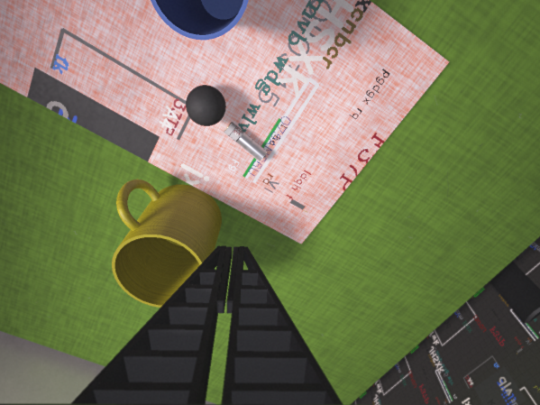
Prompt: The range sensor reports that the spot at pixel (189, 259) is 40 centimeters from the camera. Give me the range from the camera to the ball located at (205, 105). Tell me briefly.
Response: It's 30.5 centimeters away.

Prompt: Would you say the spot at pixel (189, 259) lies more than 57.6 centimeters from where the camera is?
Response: nope

